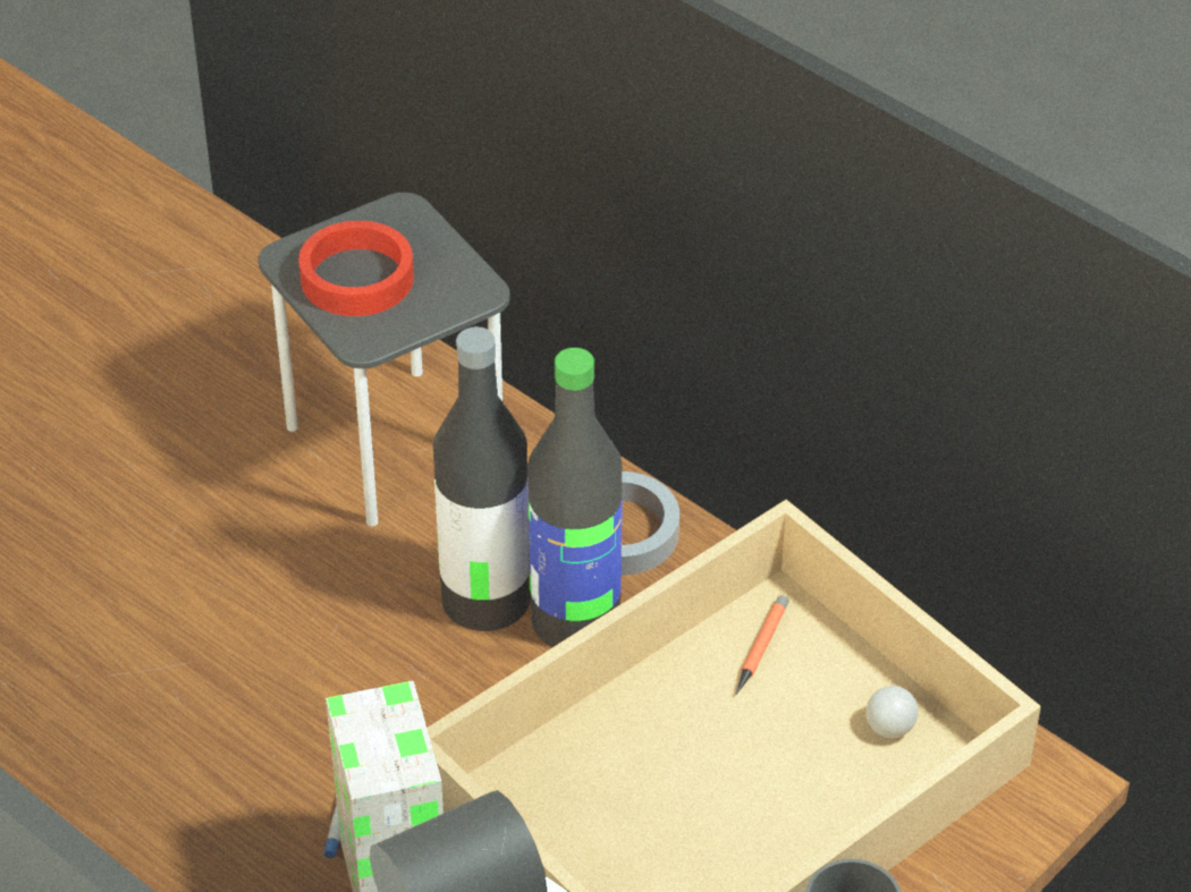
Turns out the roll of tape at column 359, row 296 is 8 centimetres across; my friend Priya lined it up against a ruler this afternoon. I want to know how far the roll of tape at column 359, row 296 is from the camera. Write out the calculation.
True size = 8.0 cm (given)
Opposite edges: (300, 268), (412, 268)
Size in pixels = 412 - 300 = 112 px
Focal length ≈ 2830 px
Depth = focal length · true size / size in pixels = 2830 · 8.0 / 112 = 202.1 cm
